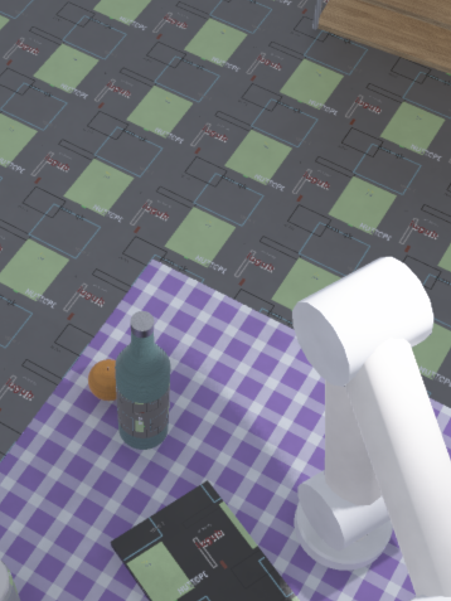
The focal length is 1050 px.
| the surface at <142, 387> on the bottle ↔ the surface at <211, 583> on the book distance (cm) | 29.4 |
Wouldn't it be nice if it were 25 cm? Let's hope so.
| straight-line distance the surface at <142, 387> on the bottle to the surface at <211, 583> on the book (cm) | 29.4 |
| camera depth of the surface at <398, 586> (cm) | 146.2 |
